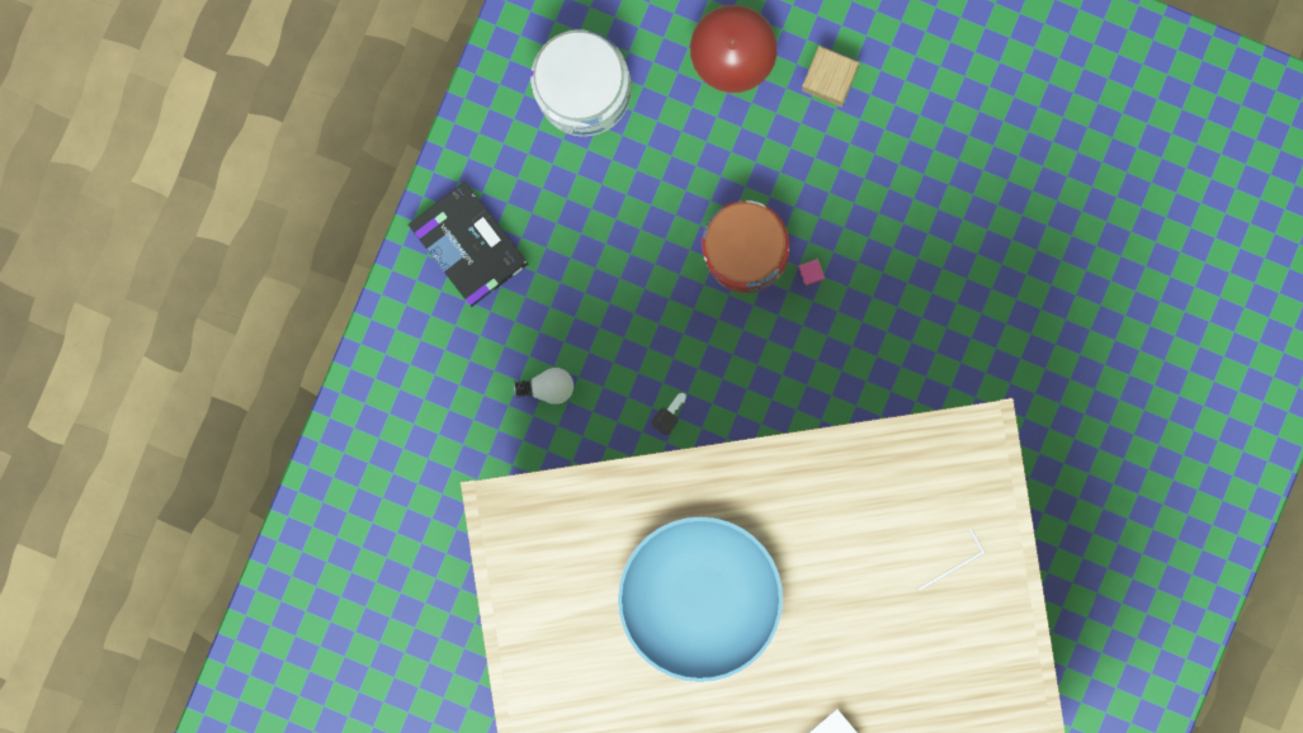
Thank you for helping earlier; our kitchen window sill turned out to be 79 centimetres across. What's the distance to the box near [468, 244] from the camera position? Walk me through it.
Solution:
Real span ~ 6.4 cm
Opposite edges: (440, 265), (496, 222)
Span in pixels = sqrt((496 - 440)**2 + (265 - 222)**2) = 71 px
Focal length ~ 4270 px
Distance = focal length * real span / span in pixels = 4270 * 6.4 / 71 = 384.9 cm
